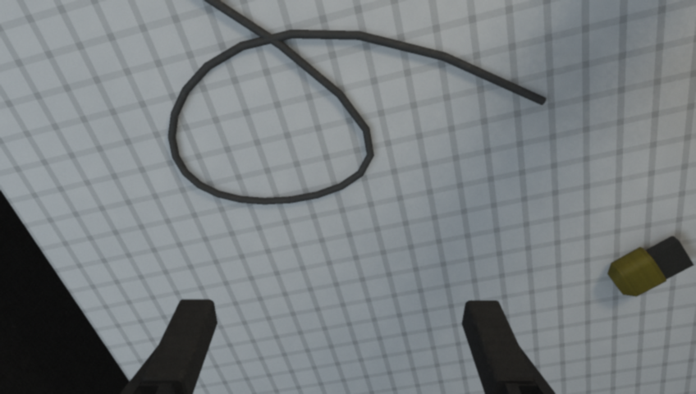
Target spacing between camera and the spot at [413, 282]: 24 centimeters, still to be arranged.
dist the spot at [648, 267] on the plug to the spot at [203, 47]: 30 centimeters
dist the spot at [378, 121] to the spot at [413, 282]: 12 centimeters
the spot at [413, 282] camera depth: 30 centimeters
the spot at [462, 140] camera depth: 26 centimeters
